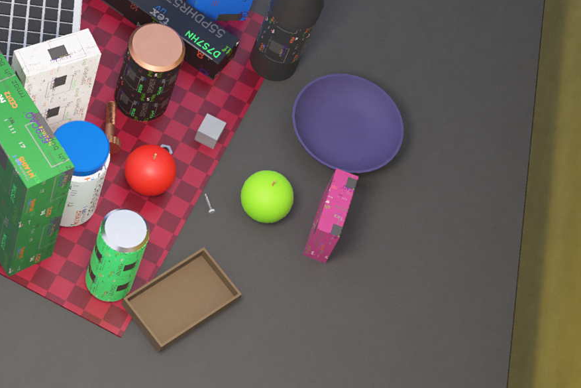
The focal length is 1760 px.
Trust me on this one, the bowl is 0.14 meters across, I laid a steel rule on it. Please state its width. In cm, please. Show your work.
True size = 14.0 cm (from the question)
No estimate is needed, so the answer is 14.0 cm.
